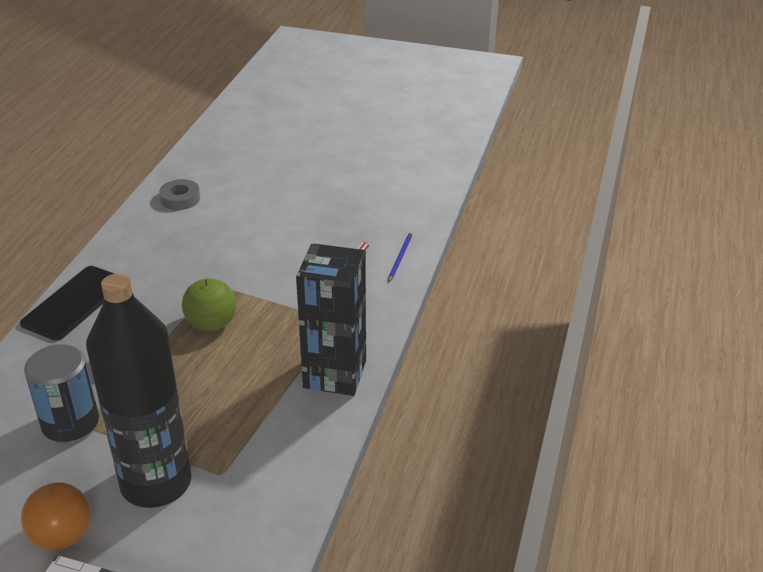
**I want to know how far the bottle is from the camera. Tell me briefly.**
Maybe 1.11 meters.

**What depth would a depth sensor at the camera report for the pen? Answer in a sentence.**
It's about 1.612 meters away.

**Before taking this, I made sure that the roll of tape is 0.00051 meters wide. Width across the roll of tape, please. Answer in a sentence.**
About 0.066 meters, going by the photo. Is 0.00051 meters a typo?

